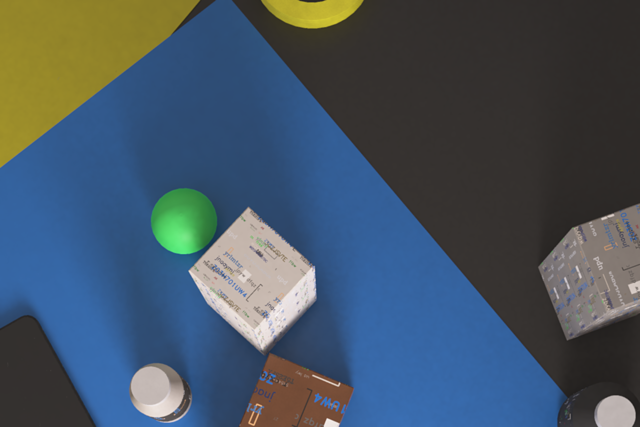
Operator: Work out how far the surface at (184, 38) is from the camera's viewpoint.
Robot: approx. 139.3 centimetres
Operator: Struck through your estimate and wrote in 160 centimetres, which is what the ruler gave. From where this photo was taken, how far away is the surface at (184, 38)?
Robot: 160 centimetres
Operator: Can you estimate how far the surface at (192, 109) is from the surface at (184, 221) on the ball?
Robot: approx. 14.4 centimetres
